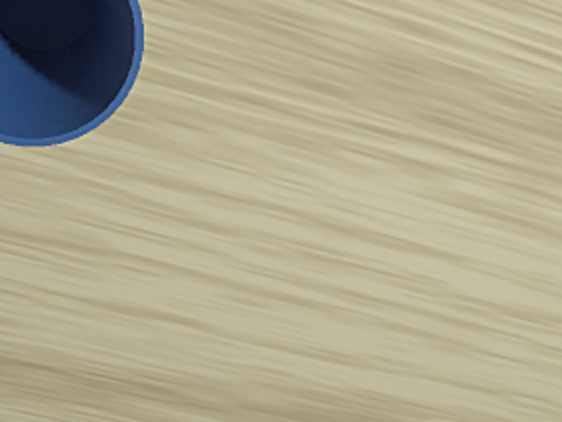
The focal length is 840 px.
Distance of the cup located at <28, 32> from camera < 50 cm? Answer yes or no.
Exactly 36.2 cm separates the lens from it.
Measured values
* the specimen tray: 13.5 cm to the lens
yes
